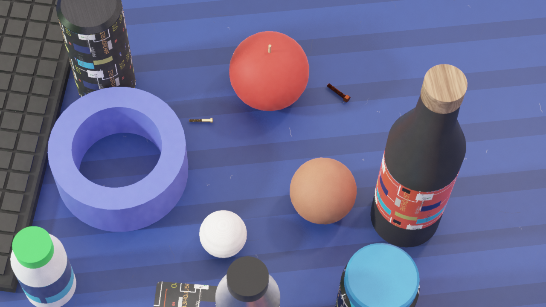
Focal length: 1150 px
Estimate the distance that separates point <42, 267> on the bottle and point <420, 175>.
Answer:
299 millimeters
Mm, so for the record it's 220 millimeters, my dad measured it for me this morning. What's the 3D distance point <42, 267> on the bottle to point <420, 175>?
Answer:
220 millimeters
